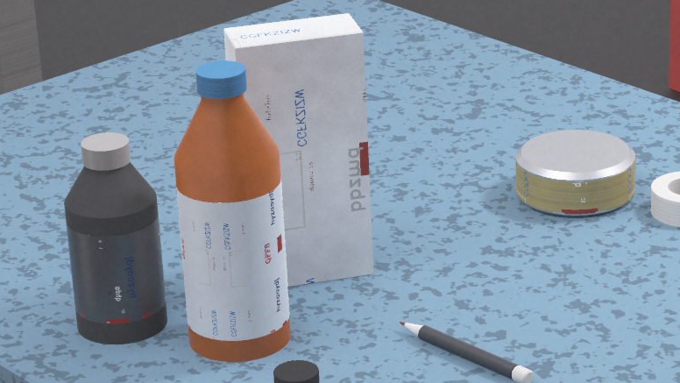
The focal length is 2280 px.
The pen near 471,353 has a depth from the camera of 1.4m.
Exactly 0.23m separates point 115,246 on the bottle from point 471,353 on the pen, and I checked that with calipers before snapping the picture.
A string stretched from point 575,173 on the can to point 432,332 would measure 0.21m.
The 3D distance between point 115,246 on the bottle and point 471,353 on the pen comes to 0.23m.
